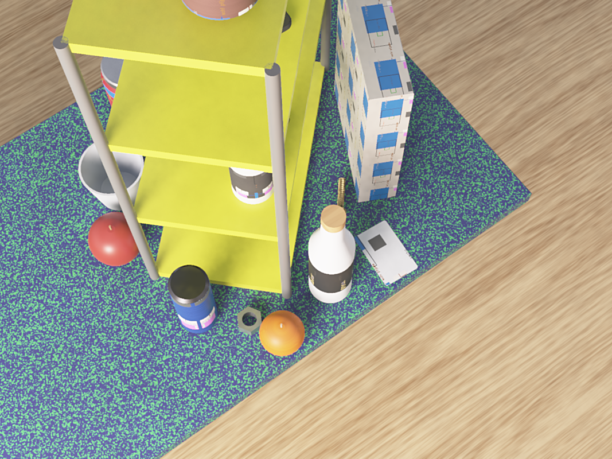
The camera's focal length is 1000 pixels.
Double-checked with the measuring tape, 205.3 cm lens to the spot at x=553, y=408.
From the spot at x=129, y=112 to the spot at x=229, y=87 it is 11 cm.
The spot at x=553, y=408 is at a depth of 205.3 cm.
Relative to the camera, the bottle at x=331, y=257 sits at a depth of 125.9 cm.
